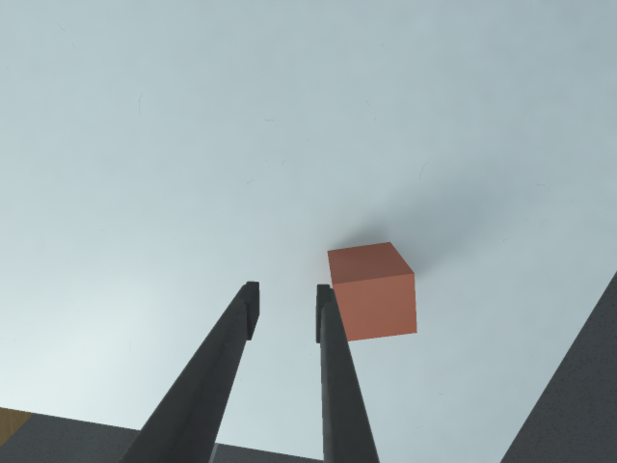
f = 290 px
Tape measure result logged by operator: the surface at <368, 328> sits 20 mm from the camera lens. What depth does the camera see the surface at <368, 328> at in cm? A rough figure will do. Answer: That 20 mm doesn't fit this picture. I'd estimate 20 cm.
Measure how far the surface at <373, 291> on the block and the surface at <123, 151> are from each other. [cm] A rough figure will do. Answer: 22 cm
